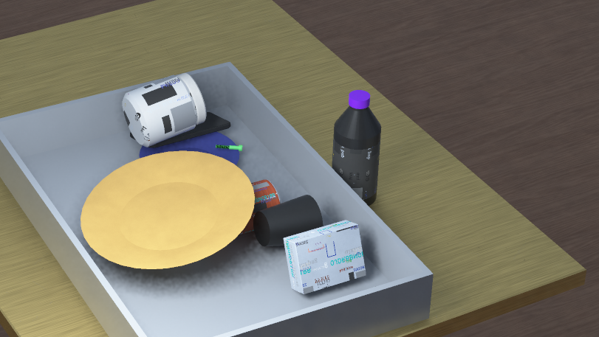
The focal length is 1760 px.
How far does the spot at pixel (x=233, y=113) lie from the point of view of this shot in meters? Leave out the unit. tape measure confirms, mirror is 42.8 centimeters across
2.75
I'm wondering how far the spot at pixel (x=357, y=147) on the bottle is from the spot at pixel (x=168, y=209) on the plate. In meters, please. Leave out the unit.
0.29
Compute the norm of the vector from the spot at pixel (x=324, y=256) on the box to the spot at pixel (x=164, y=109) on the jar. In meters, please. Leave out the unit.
0.36
